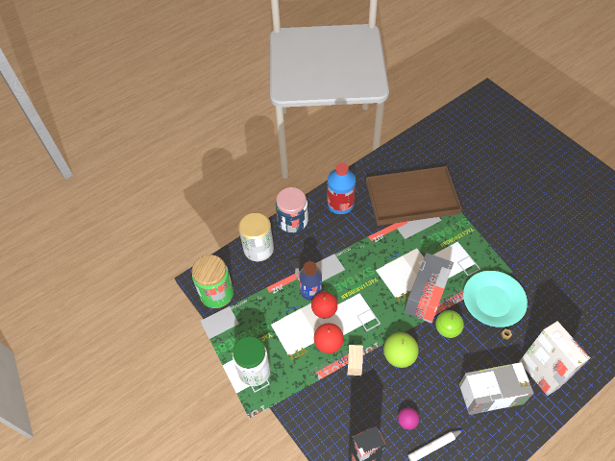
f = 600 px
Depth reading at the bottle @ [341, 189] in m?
1.434 meters
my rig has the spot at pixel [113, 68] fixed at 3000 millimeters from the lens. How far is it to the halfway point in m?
1.5 meters
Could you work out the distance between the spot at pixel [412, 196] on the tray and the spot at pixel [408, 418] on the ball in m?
0.586 meters
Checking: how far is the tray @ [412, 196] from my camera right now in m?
1.554 meters
